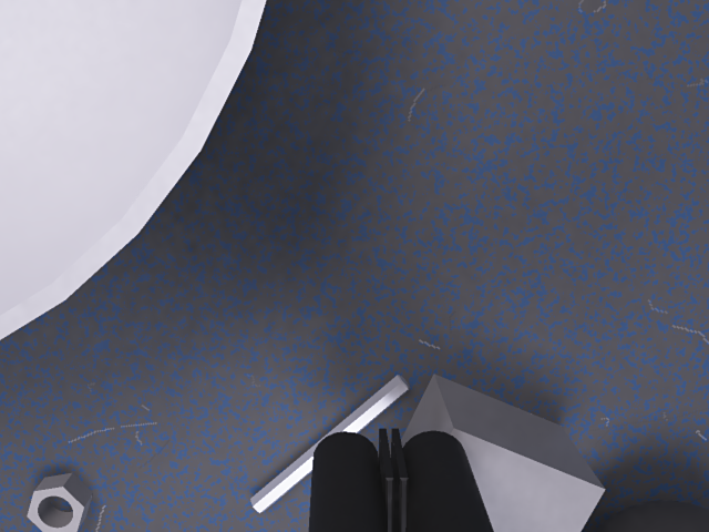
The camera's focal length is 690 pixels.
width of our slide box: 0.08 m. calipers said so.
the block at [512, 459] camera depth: 0.14 m
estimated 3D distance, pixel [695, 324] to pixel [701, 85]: 0.05 m
